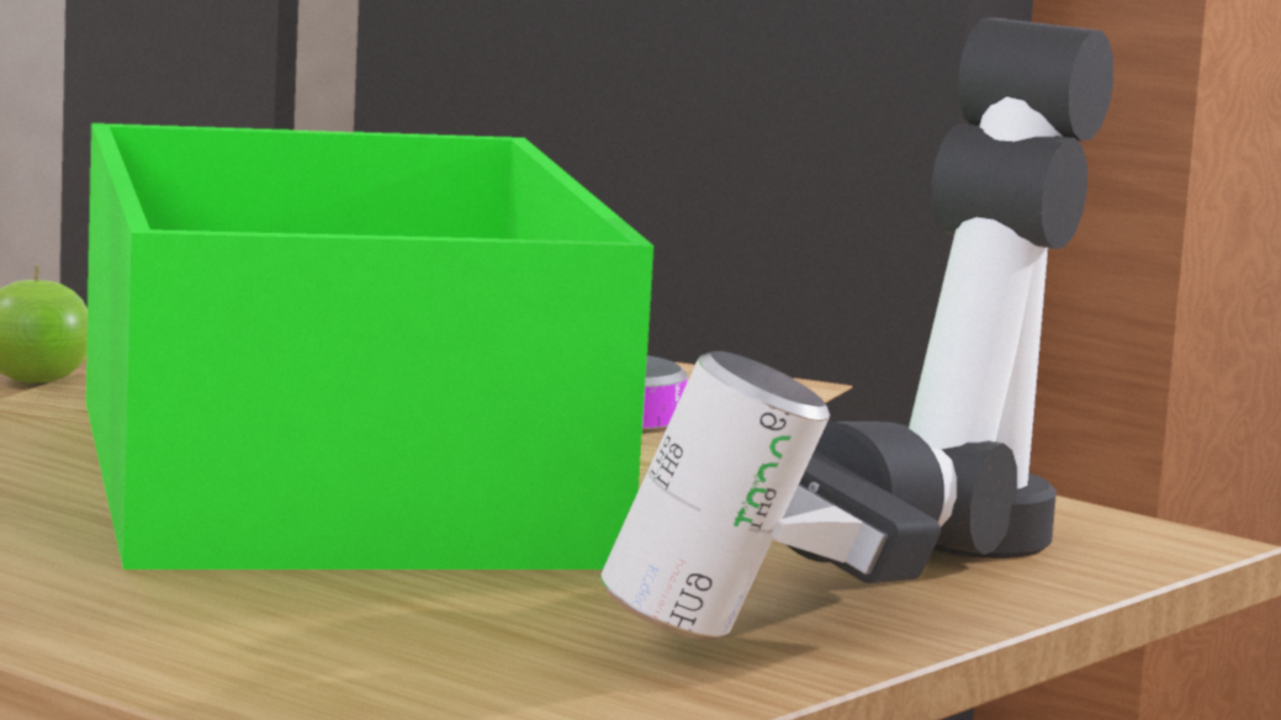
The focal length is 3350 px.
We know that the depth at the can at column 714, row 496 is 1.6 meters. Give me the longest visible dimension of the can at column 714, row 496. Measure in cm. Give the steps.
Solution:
Distance ~ 160.0 cm (given)
Endpoints: (654, 624), (772, 369)
Size in the image = sqrt((772 - 654)**2 + (624 - 369)**2) = 281 px
True size = distance * size in the image / focal length = 160.0 * 281 / 3350 = 13.4 cm
